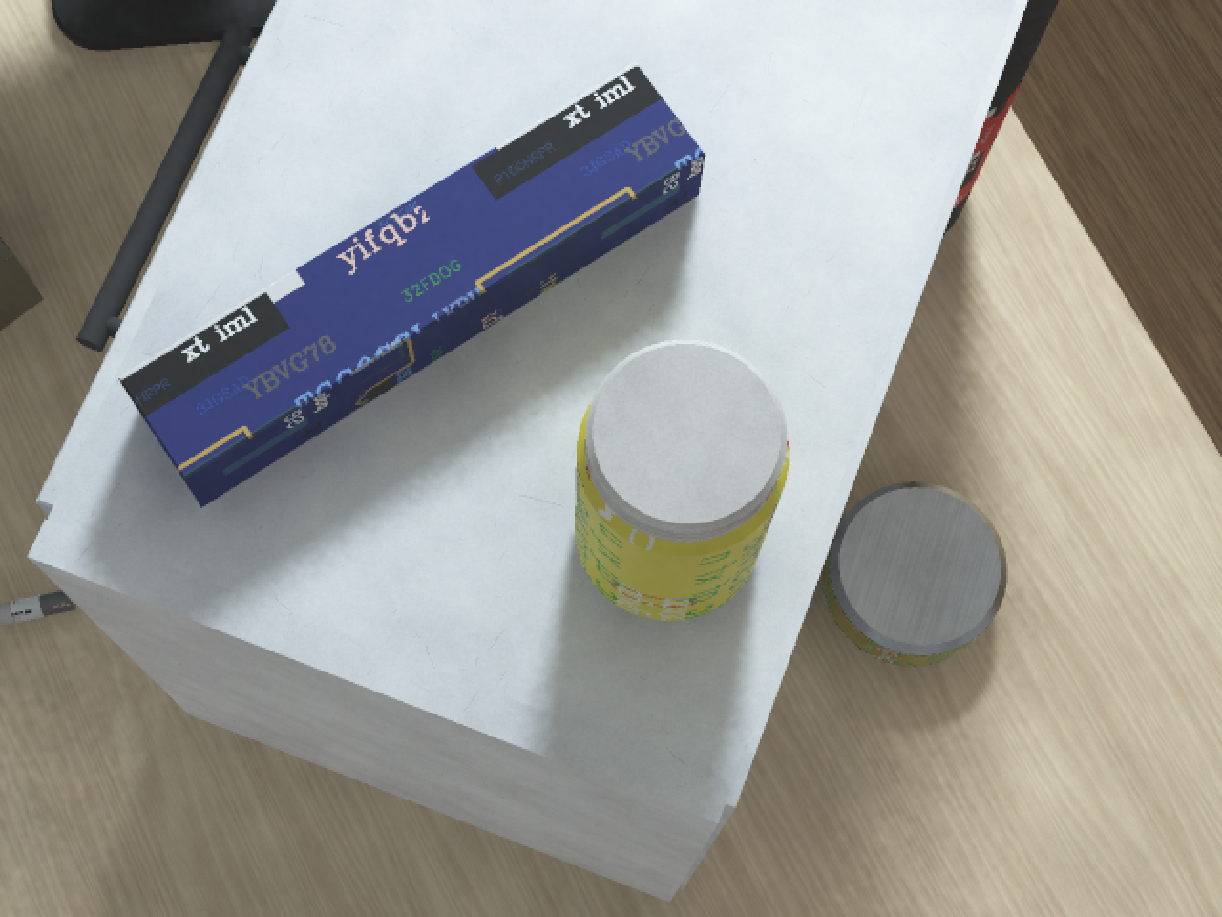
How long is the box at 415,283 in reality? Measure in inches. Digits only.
8
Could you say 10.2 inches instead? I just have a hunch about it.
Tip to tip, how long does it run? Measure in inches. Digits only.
8
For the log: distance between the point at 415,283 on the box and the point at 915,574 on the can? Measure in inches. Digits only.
15
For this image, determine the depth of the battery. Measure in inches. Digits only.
39.3
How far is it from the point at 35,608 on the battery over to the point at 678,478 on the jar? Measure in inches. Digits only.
20
